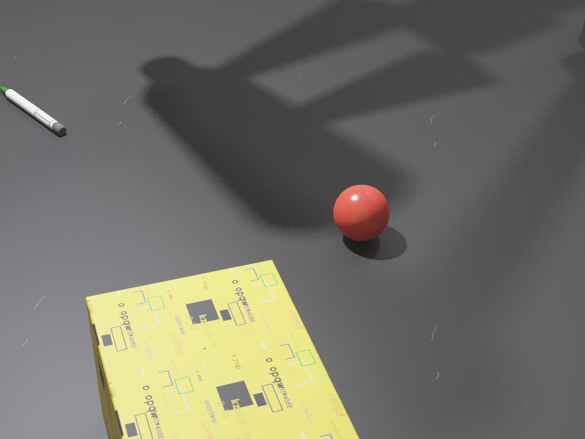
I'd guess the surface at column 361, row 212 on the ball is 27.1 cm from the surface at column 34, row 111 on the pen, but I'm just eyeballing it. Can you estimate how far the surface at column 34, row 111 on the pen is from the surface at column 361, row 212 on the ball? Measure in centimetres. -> 33.3 cm.
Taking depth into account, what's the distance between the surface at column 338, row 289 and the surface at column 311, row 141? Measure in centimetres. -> 19.5 cm.
